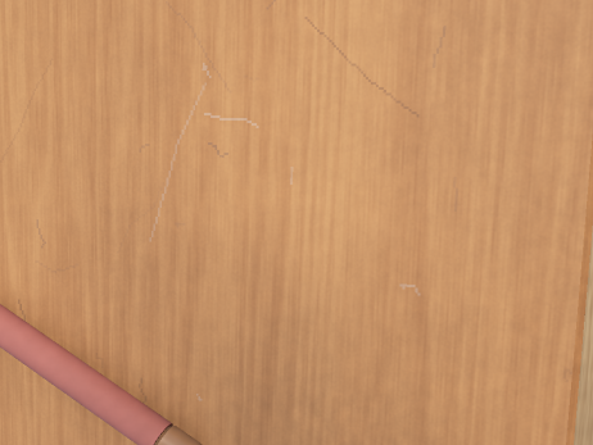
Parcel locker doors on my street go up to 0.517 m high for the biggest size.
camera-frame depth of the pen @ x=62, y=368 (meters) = 0.166
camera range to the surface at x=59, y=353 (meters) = 0.169
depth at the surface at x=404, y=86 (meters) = 0.143
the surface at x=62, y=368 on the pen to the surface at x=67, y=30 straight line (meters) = 0.092
